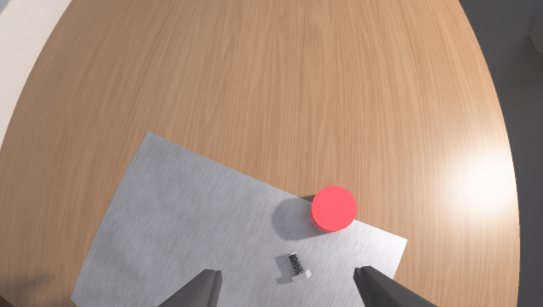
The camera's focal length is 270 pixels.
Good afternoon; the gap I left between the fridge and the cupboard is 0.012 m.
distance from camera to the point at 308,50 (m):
0.398
